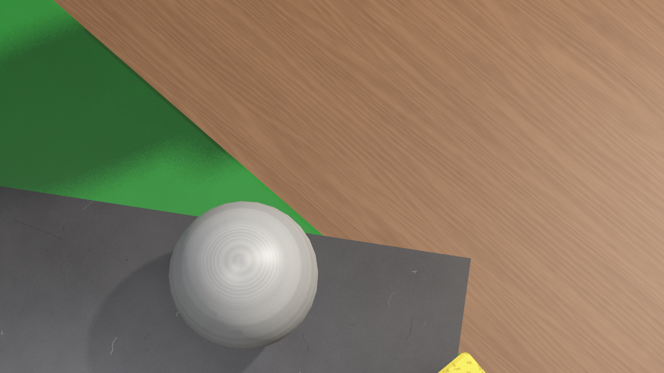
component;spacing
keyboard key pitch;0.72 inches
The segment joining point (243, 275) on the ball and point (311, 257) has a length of 1.5 inches.
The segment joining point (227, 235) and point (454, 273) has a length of 4.8 inches.
